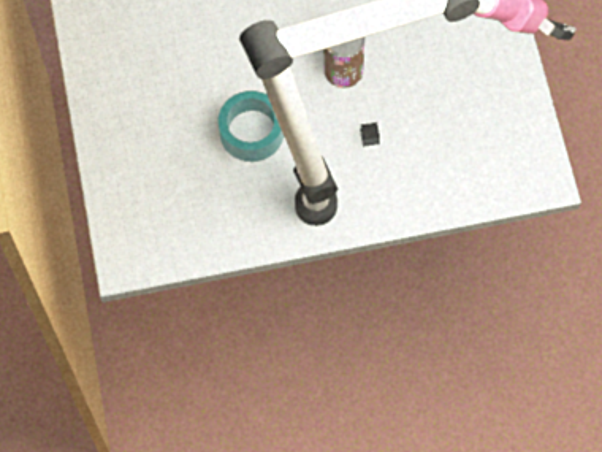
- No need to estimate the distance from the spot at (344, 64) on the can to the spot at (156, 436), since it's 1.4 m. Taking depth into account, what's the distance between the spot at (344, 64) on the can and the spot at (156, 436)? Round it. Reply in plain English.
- The distance from the spot at (344, 64) on the can to the spot at (156, 436) is 1.4 m.
